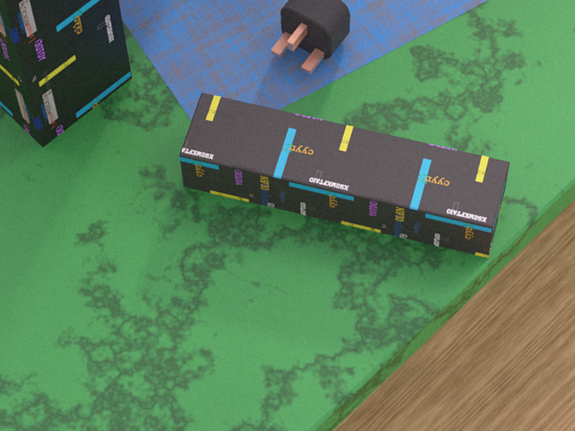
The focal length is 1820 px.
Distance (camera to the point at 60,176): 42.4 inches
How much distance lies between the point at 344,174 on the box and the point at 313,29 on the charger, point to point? 4.2 inches.
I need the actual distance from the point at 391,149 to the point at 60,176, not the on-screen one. 7.8 inches.
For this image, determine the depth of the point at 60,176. 42.4 inches.
